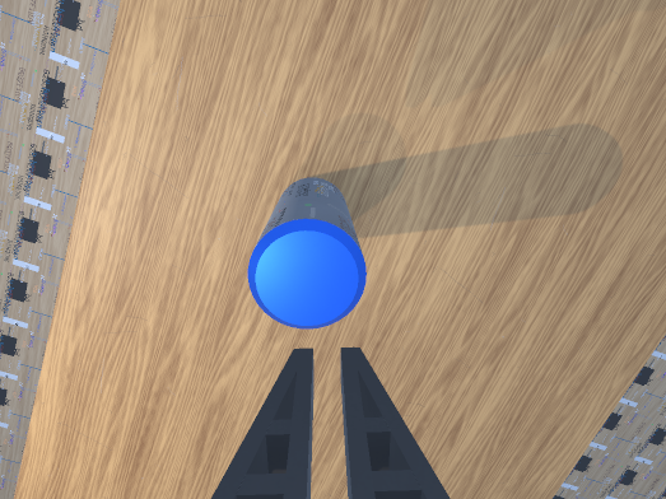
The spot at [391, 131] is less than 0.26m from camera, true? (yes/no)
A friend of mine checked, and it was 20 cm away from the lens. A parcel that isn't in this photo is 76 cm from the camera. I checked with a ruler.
Yes
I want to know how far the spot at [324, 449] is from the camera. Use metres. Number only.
0.267
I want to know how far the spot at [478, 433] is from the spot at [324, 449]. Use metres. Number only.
0.105
